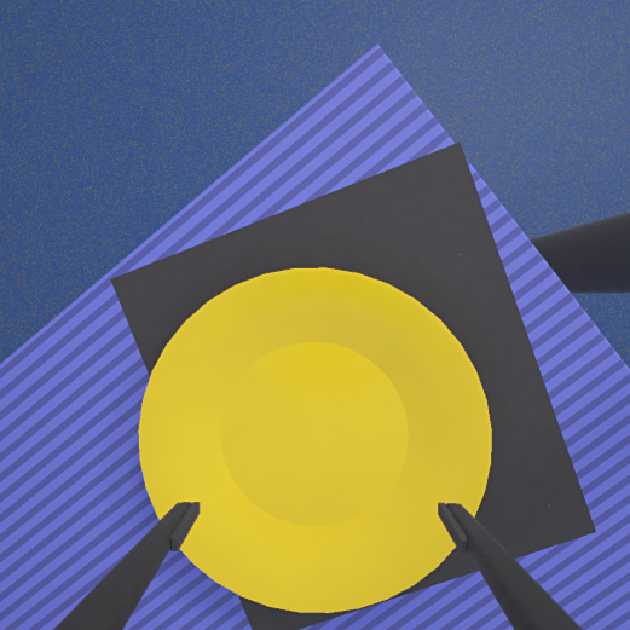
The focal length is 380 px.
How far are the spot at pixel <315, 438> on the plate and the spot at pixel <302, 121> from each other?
19.6 cm
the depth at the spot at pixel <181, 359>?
22.7 cm
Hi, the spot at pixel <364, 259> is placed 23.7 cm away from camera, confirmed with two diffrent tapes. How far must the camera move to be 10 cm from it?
13.7 cm
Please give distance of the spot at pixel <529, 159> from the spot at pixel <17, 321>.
130.5 cm
